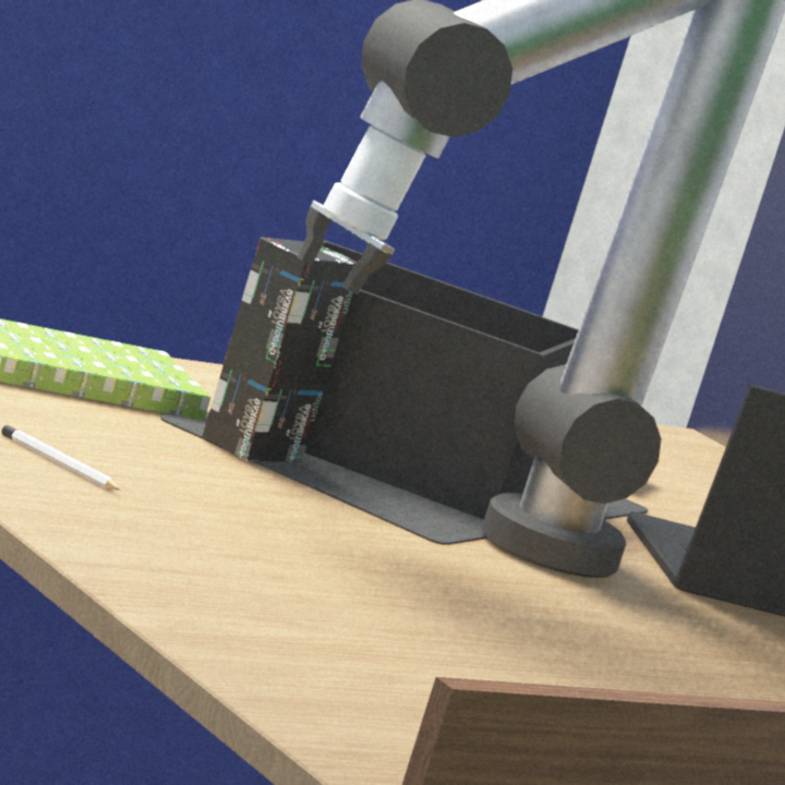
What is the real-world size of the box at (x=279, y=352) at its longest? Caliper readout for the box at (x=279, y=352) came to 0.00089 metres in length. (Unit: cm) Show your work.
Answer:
0.00089 metres can't be right, so I'll go by the picture.
Depth ≈ 300.0 cm
Edges: (249, 460), (306, 263)
Size in the image = sqrt((306 - 249)^2 + (460 - 263)^2) = 205 px
Focal length ≈ 3200 px
Real size = depth * size in the image / focal length = 300.0 * 205 / 3200 = 19.2 cm
